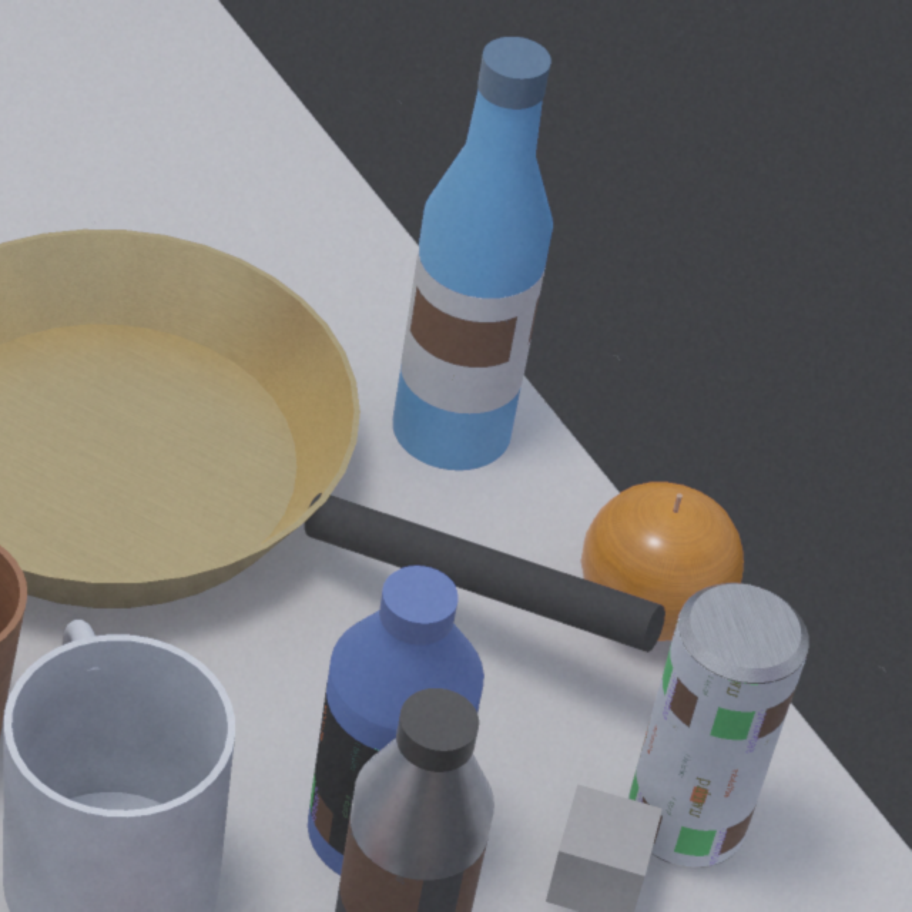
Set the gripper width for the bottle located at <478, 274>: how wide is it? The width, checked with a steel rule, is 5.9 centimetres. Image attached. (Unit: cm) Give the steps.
Real size ≈ 5.9 cm, as given
So the width is 5.9 cm.
